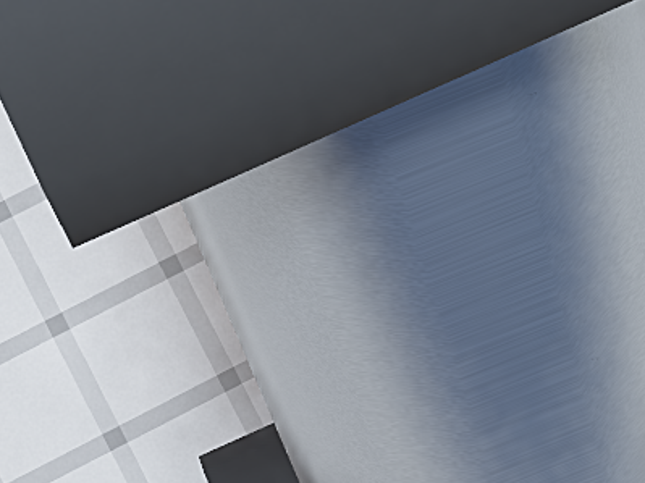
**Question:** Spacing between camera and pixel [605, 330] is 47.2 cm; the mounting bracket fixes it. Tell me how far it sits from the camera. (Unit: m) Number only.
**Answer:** 0.472

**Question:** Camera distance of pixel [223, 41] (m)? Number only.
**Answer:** 0.367

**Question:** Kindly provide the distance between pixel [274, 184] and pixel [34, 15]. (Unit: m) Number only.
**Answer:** 0.07

